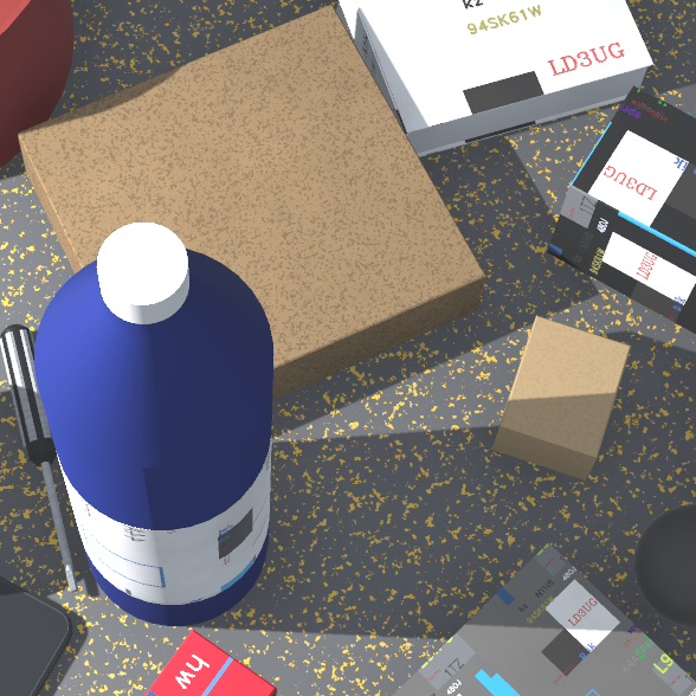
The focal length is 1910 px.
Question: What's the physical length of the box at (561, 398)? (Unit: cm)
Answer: 6.7 cm.

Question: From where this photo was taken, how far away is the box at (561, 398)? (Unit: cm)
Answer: 90 cm.

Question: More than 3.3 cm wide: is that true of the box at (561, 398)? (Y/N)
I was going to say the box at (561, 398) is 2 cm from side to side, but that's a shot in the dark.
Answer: Y.

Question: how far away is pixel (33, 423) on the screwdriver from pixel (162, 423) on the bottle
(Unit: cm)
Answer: 26.1 cm.

